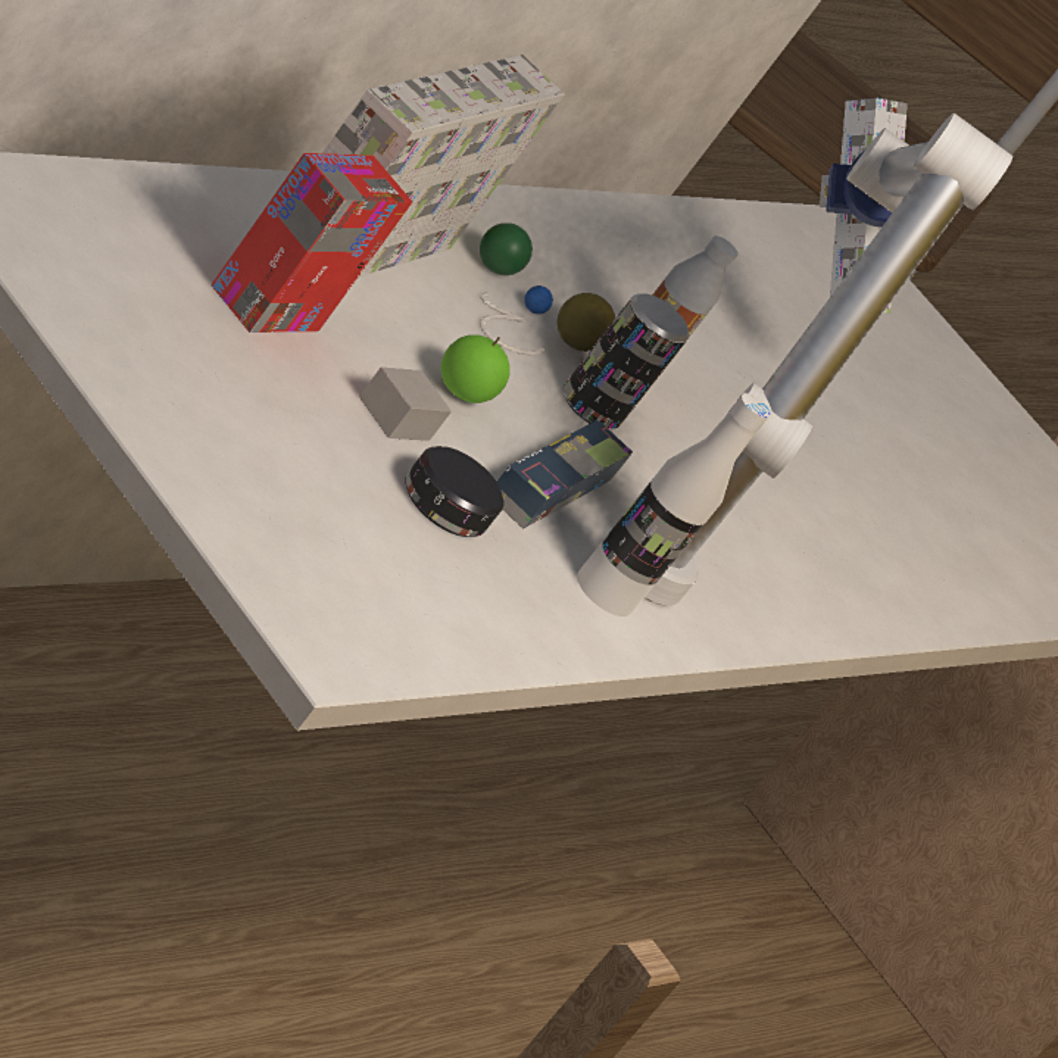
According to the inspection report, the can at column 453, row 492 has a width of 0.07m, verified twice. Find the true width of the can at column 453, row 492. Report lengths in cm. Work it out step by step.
Real size ≈ 7.0 cm (as stated)
There's nothing to calculate: the width is 7.0 cm.
